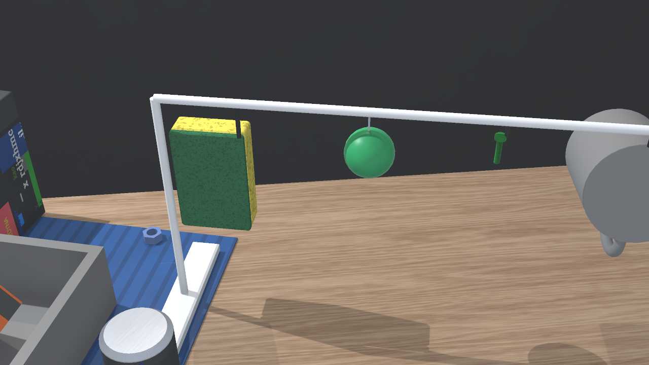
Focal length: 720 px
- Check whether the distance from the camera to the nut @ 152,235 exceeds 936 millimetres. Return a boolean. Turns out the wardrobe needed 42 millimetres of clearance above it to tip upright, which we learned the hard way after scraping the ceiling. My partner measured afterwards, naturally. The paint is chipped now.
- False.
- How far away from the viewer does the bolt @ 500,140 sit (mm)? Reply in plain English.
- The depth is 576 millimetres.
